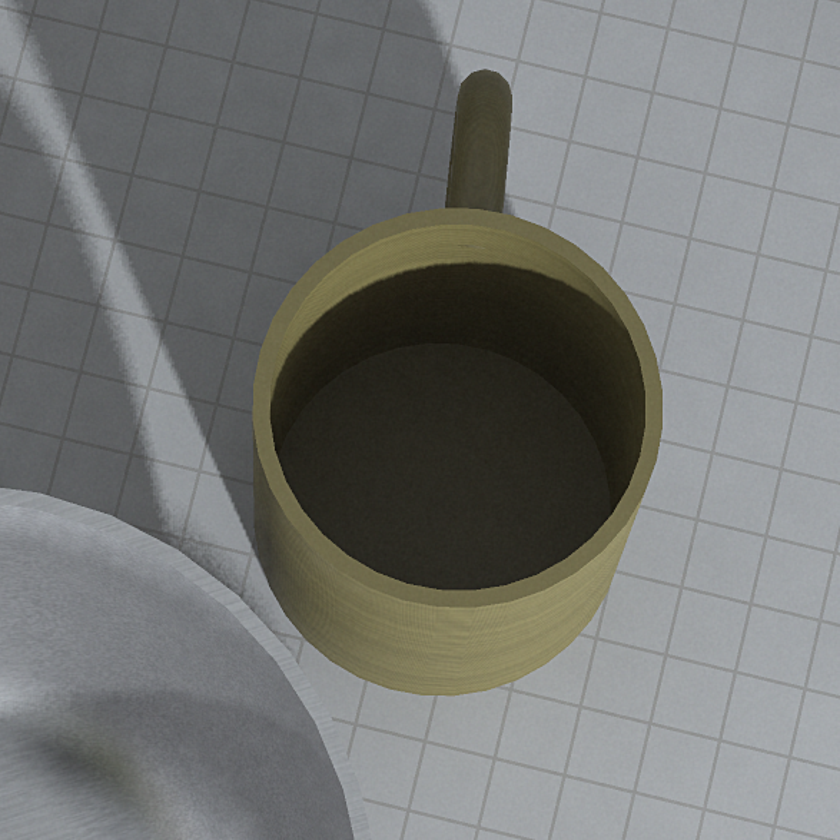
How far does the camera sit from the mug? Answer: 35 in.
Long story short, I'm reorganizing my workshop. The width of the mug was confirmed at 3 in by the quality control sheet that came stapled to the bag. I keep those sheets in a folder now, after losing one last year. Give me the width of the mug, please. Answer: 3 in.
